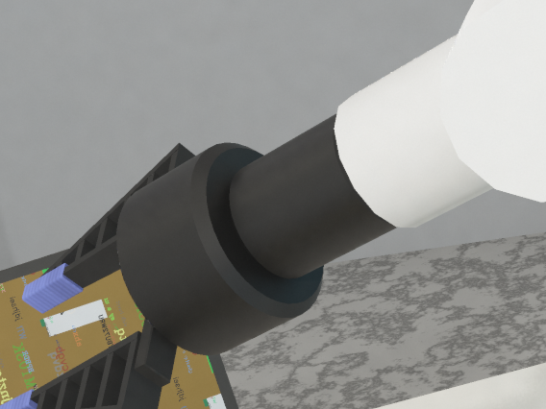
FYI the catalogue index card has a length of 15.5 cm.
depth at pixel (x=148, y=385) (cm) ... 58.1
